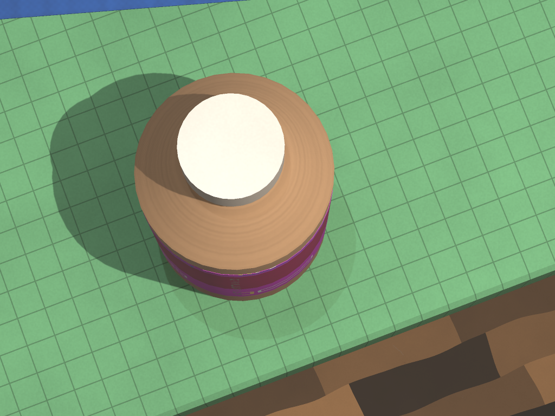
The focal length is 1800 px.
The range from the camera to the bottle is 19.7in.
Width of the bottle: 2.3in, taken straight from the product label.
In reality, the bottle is 2.3in wide.
